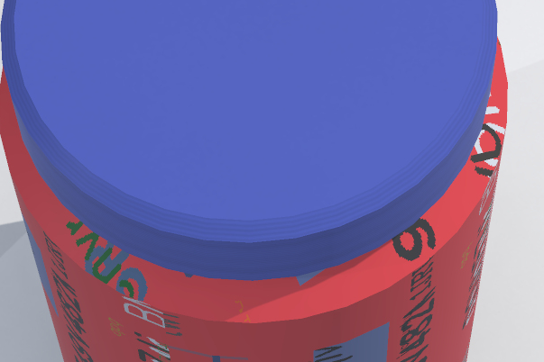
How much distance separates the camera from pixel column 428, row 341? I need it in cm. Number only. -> 29.2
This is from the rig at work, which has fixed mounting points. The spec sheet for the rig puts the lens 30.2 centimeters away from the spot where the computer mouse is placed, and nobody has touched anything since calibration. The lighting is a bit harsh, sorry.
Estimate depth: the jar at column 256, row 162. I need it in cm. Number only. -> 24.9
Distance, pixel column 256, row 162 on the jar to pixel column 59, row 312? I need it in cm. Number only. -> 6
